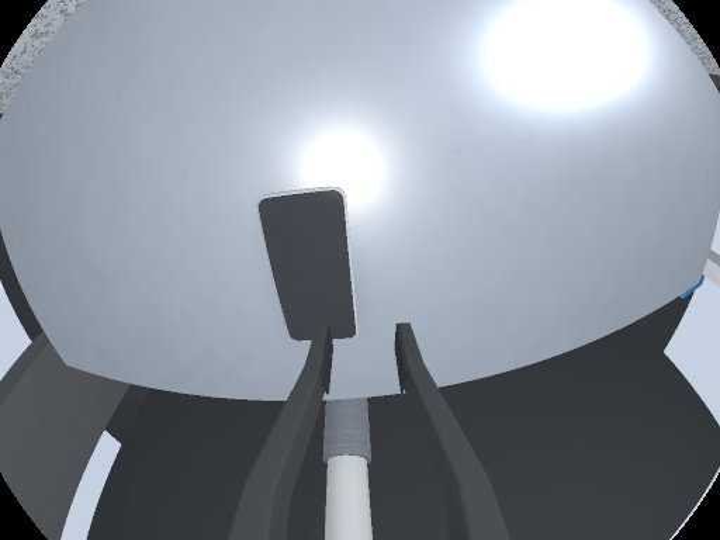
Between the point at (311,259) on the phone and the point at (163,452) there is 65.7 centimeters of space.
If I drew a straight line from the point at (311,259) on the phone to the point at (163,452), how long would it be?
65.7 centimeters

